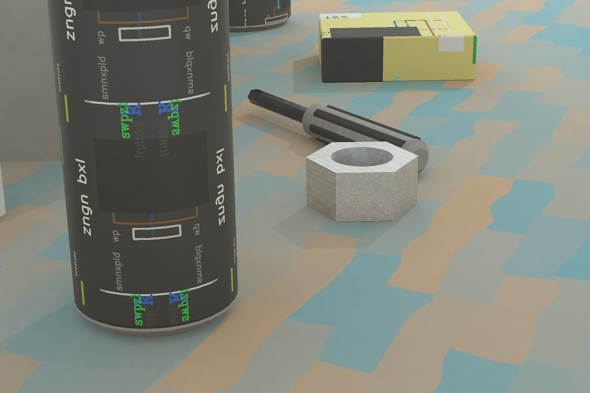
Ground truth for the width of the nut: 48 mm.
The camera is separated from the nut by 459 mm.
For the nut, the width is 48 mm.
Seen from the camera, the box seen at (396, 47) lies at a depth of 677 mm.
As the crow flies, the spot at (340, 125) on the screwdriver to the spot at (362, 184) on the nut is 94 mm.
